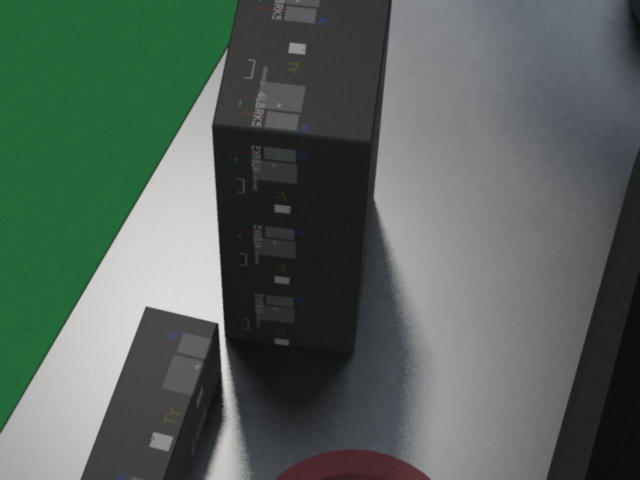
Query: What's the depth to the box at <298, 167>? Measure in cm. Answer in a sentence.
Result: Along the camera's viewing axis, the box at <298, 167> is 61.1 cm out.
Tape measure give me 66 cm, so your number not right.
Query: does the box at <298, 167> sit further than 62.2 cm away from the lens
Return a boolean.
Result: true
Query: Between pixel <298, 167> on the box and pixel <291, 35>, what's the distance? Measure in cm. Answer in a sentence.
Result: The direct distance between pixel <298, 167> on the box and pixel <291, 35> works out to 6.2 cm.
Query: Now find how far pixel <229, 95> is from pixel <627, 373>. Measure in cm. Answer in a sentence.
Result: Measured in 3D, the distance from pixel <627, 373> to pixel <229, 95> is 28 cm.
